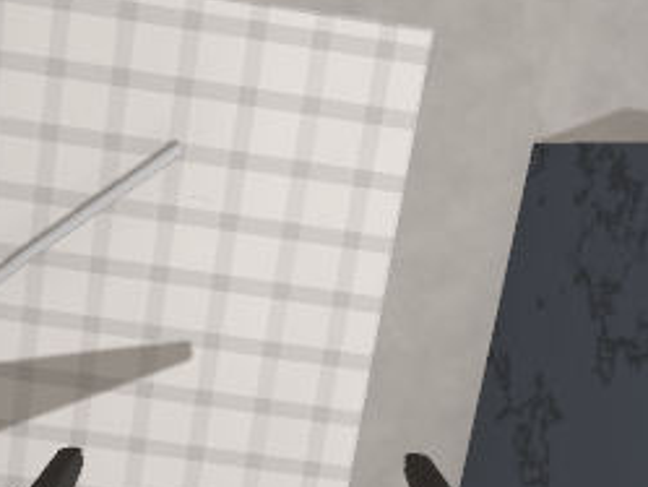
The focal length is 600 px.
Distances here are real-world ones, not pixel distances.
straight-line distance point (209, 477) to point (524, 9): 777 mm
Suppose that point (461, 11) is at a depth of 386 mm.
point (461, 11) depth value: 386 mm
